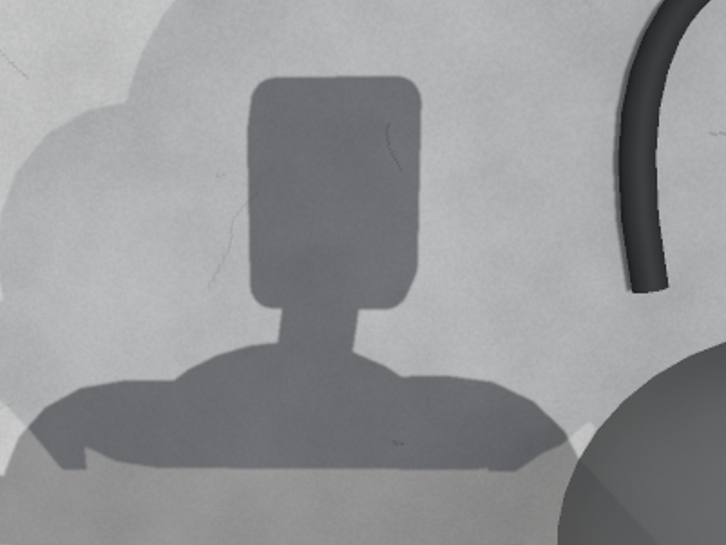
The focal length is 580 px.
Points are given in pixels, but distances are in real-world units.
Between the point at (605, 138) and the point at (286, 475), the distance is 102 mm.
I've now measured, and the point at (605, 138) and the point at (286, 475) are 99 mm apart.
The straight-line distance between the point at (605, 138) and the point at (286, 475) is 99 mm.
